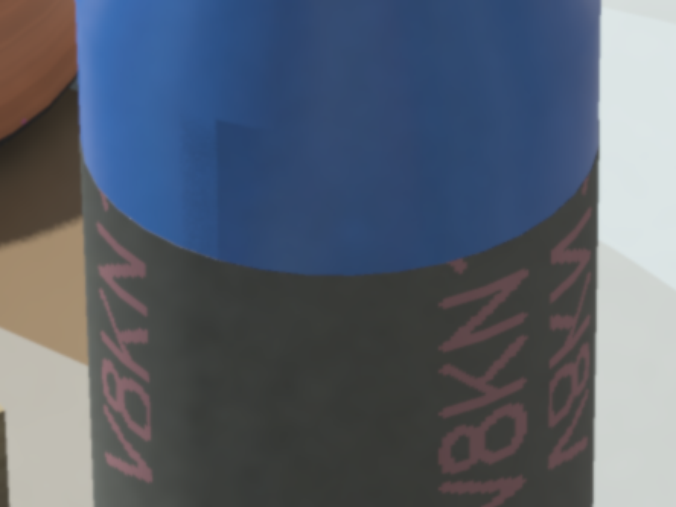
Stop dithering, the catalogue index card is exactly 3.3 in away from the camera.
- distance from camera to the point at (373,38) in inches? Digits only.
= 23.1
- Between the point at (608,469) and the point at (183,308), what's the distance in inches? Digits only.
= 5.4
